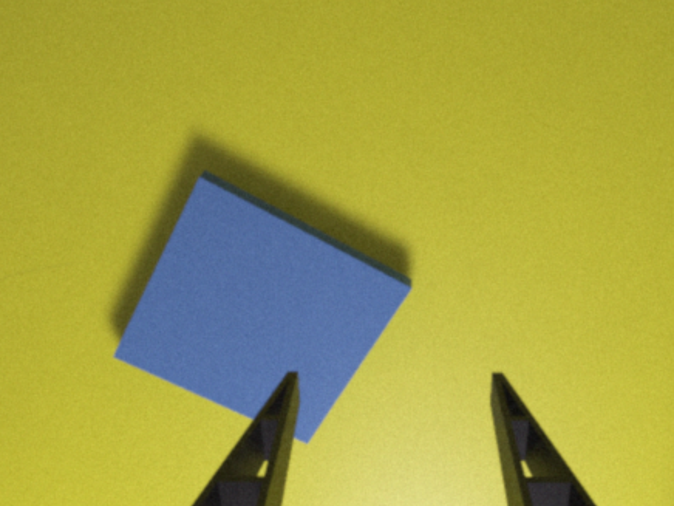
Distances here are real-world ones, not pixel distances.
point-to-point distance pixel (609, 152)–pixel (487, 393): 104mm.
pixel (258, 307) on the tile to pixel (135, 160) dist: 65mm.
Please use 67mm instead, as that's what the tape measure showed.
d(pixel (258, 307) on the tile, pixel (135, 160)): 67mm.
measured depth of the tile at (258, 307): 272mm.
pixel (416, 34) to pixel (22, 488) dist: 256mm.
